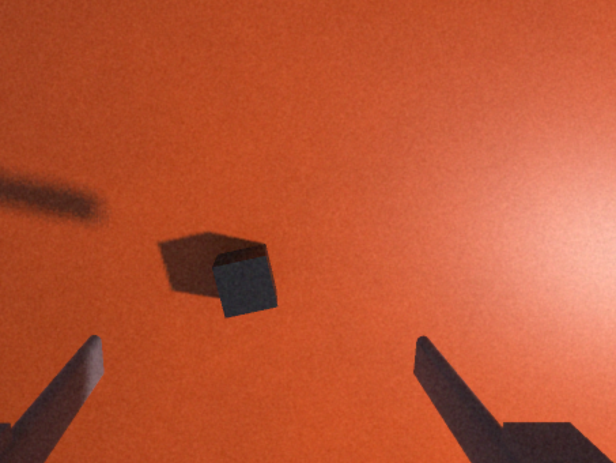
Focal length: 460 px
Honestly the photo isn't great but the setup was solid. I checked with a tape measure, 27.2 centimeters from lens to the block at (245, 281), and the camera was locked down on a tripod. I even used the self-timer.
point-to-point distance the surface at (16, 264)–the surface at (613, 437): 44.7 centimeters.
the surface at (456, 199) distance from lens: 30.9 centimeters.
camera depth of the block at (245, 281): 27.2 centimeters.
